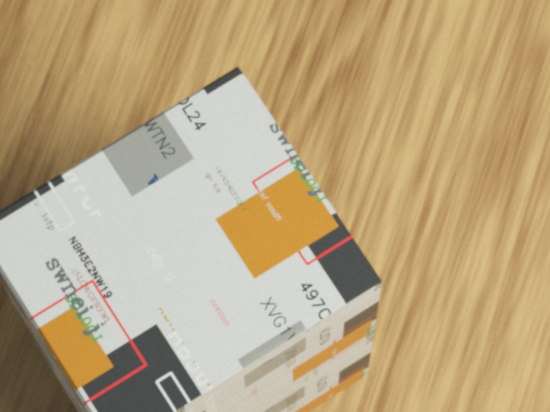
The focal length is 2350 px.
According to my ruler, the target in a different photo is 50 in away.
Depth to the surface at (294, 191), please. 23.6 in.
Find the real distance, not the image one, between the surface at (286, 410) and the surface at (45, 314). 4.5 in.
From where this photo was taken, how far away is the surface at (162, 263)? 23.4 in.
